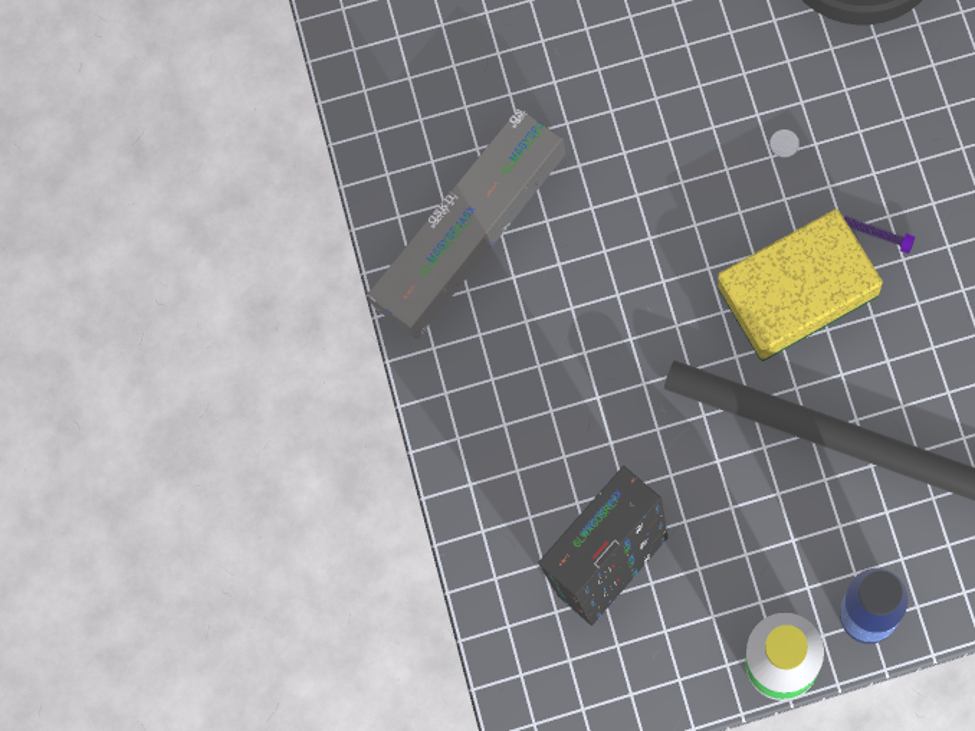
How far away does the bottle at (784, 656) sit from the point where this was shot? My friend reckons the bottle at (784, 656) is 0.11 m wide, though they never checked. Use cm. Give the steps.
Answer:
Physical size ≈ 5.5 cm
Edge pixels: (747, 656), (823, 656)
Size in the image = 823 - 747 = 76 px
Focal length ≈ 2120 px
Distance = focal length · physical size / size in the image = 2120 · 5.5 / 76 = 153.4 cm
